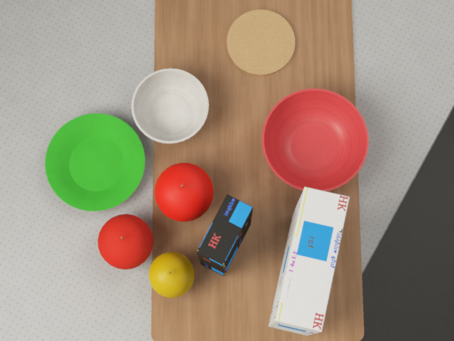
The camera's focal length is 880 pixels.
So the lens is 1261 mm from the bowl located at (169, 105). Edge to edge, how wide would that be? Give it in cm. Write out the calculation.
Distance = 126.1 cm (given)
Edge pixels: (143, 79), (197, 132)
Size in the image = √((197 - 143)² + (132 - 79)²) = 76 px
True size = distance × size in the image / focal length = 126.1 × 76 / 880 = 10.9 cm
